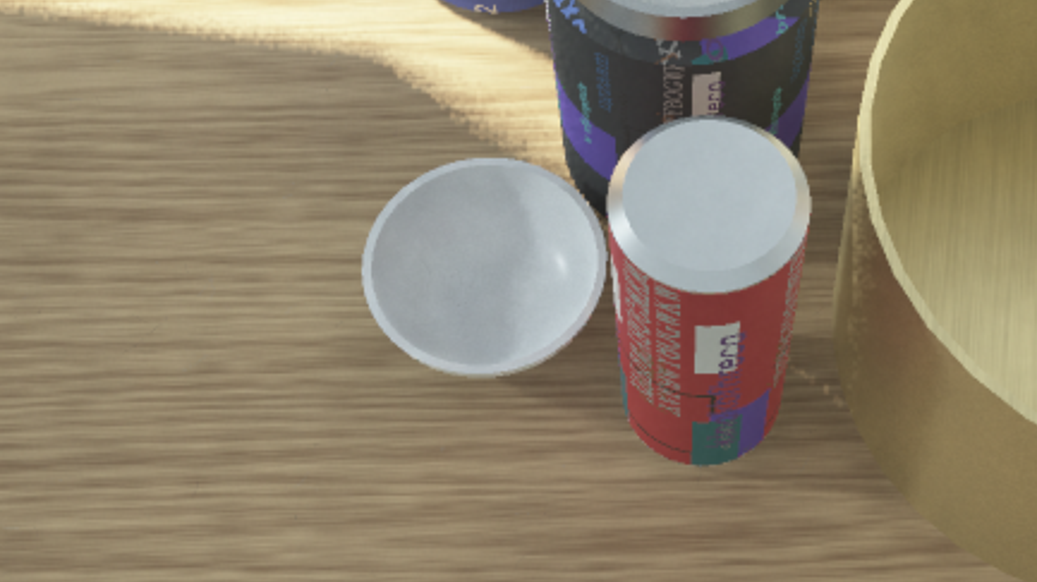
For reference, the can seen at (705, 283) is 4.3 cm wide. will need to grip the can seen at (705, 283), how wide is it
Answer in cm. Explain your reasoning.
True size = 4.3 cm (given)
Answer: 4.3 cm
